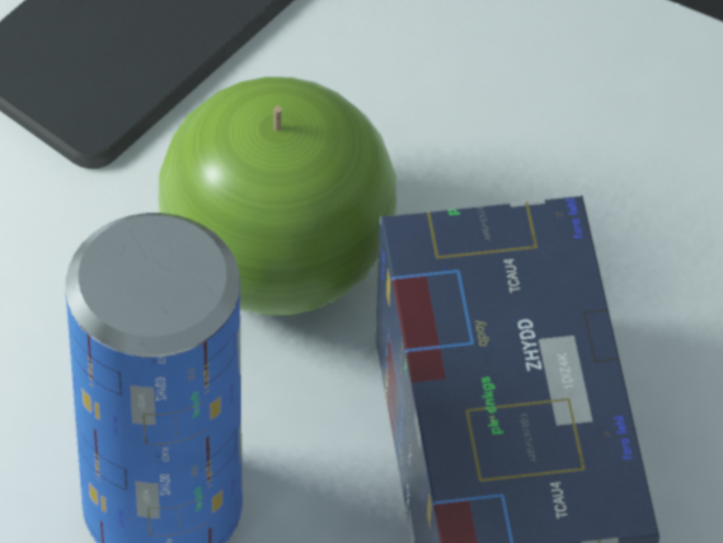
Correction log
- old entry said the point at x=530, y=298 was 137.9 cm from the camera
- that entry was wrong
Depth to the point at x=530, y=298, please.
The point at x=530, y=298 is at a depth of 118.5 cm.
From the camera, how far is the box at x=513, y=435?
The box at x=513, y=435 has a depth from the camera of 115.5 cm.
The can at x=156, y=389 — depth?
Relative to the camera, the can at x=156, y=389 sits at a depth of 111.5 cm.
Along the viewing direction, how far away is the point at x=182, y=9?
Along the camera's viewing axis, the point at x=182, y=9 is 133.5 cm out.
